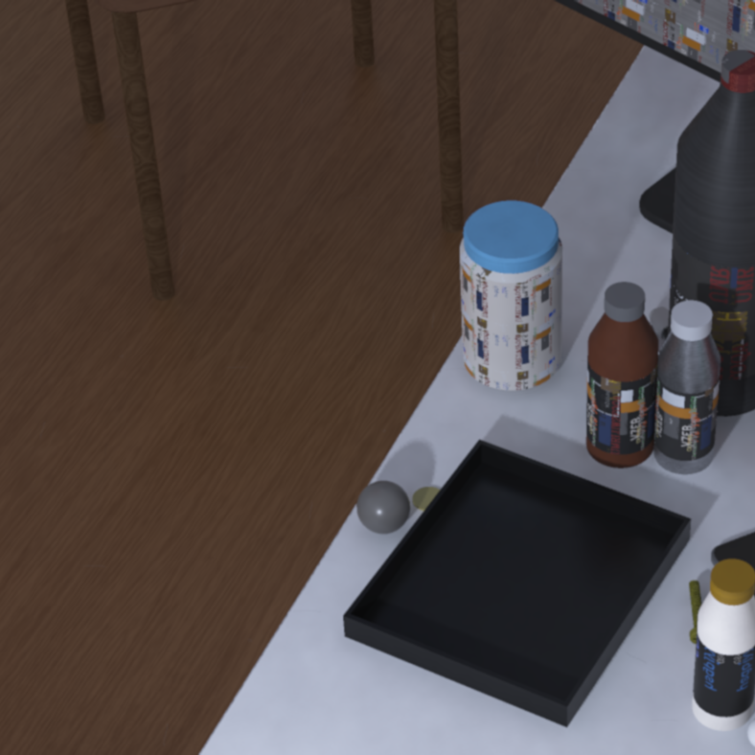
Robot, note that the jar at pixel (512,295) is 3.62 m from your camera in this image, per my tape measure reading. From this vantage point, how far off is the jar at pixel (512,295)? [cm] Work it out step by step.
Distance = 362.0 cm, as given
Answer: 362.0 cm
